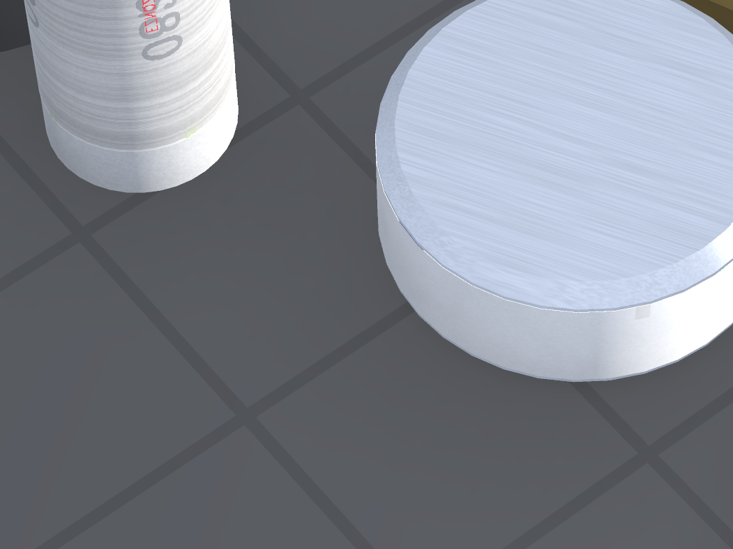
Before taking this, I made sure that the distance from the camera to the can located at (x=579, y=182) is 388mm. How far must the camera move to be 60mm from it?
That comes to 328mm.
